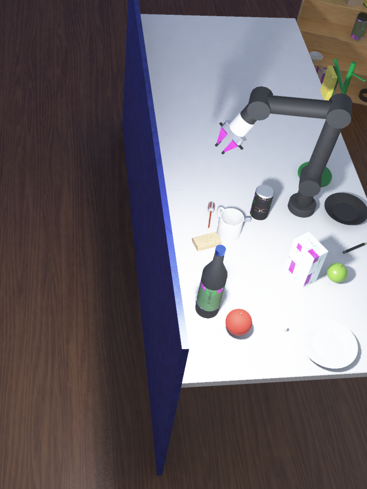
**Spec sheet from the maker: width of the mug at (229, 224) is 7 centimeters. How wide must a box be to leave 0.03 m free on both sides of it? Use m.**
0.13 m.

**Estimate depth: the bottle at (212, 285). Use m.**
About 1.74 m.

